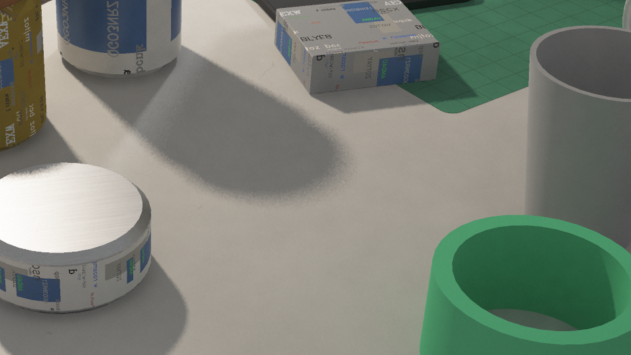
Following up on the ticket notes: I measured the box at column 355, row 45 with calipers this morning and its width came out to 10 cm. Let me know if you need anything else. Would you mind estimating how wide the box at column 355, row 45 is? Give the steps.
Physical size ~ 10.0 cm (from the question)
No estimate is needed, so the answer is 10.0 cm.
